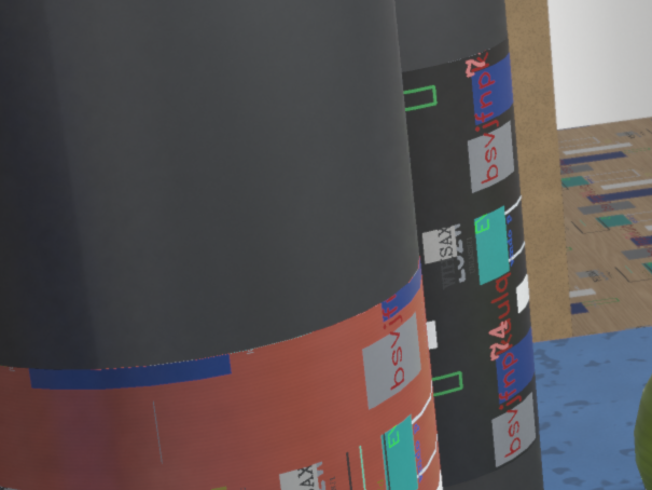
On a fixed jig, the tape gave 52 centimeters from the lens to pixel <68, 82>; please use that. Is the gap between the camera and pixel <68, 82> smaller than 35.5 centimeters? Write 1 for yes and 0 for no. 0
